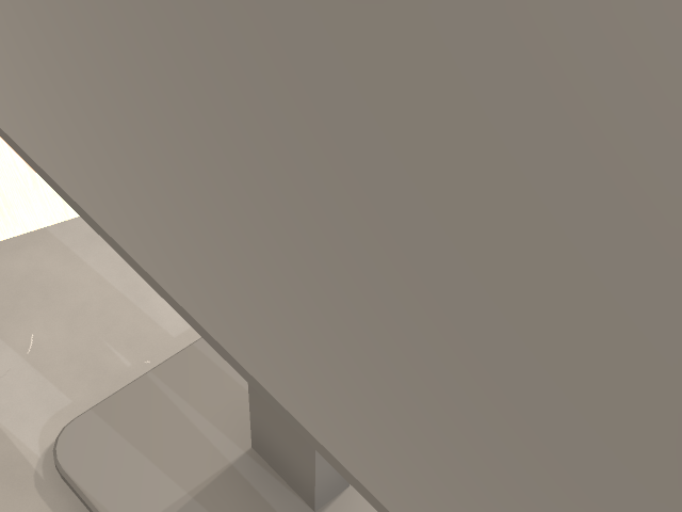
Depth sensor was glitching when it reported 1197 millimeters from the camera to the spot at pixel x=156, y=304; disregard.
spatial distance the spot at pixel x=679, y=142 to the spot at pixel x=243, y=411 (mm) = 453
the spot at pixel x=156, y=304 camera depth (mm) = 805
